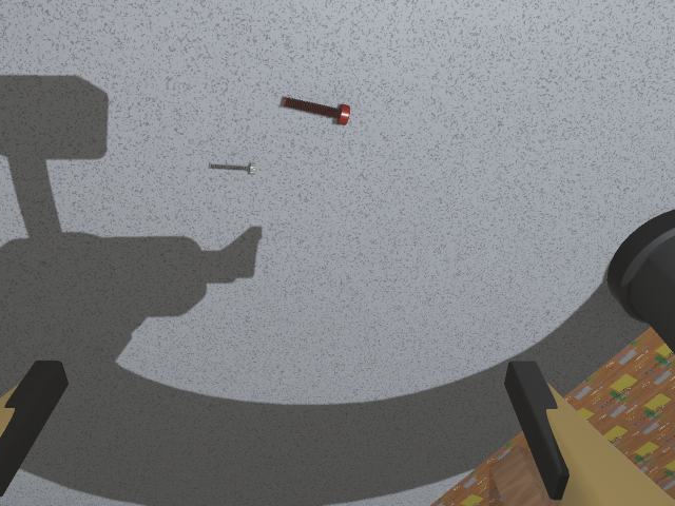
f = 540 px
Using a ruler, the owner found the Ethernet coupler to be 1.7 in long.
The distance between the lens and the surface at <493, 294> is 15.6 in.
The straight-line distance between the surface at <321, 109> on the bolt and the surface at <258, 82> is 1.5 in.
